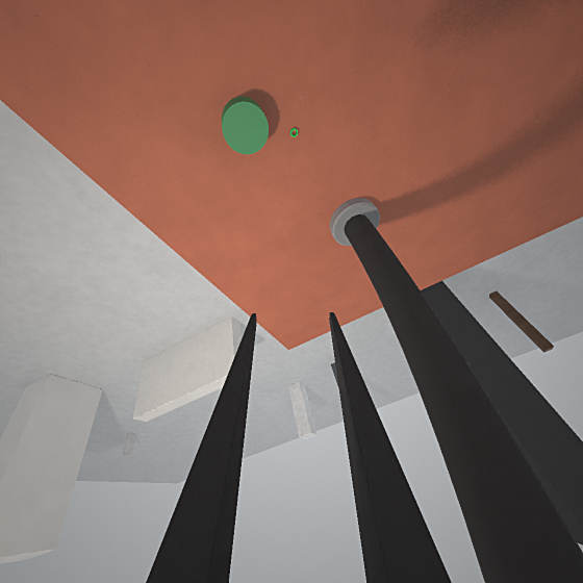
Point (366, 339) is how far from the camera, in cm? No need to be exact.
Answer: 245
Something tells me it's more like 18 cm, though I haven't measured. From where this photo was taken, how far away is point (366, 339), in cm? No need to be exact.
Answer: 245
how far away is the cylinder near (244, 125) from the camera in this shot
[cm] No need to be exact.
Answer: 31
